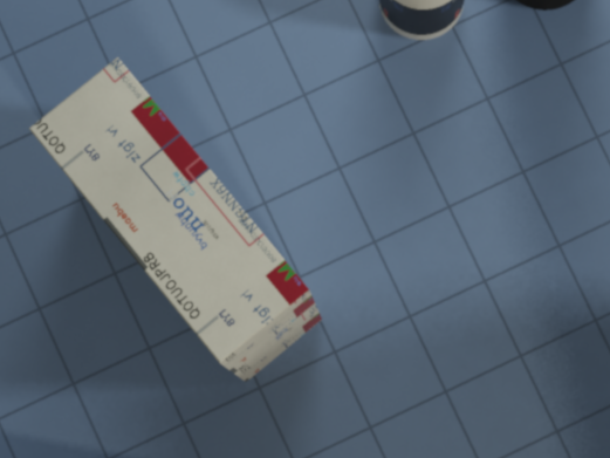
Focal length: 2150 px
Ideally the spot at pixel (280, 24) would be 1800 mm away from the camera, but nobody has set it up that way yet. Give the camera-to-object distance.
~1369 mm
